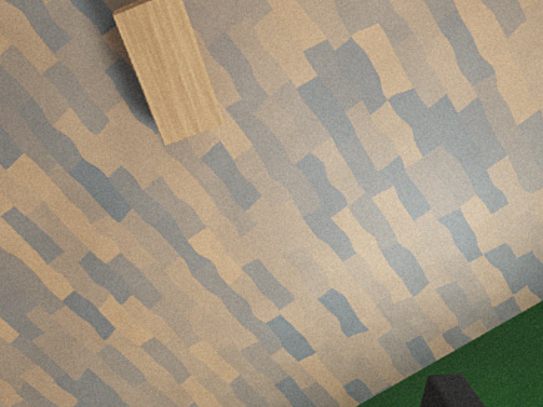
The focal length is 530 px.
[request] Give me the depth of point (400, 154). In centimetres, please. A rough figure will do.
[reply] 38
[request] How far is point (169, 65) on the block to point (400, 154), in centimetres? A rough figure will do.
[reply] 17
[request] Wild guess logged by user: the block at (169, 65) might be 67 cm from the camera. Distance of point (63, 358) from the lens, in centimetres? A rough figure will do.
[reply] 39
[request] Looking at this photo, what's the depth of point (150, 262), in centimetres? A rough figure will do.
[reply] 37
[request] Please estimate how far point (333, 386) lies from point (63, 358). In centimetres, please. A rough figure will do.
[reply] 23
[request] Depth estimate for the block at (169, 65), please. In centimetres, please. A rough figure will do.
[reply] 29
